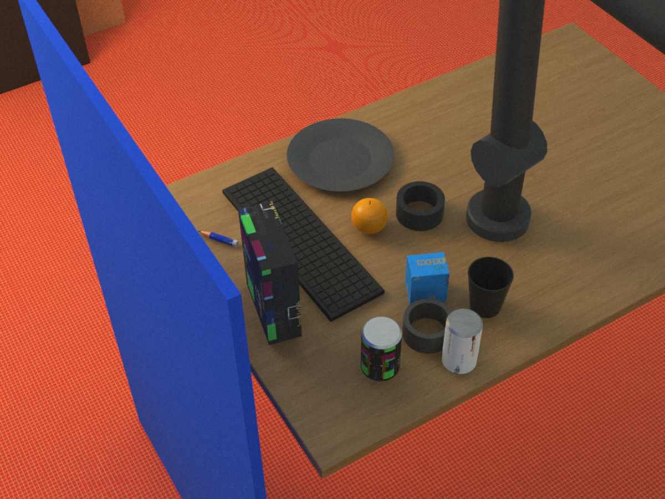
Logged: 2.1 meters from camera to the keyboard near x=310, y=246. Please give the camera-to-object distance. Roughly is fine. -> 2.1 meters
